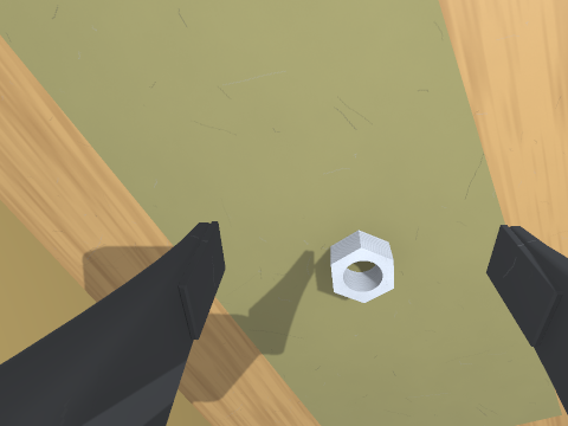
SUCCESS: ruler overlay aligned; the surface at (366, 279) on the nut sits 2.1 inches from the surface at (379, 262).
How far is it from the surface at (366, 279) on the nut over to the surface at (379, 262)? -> 2.1 inches
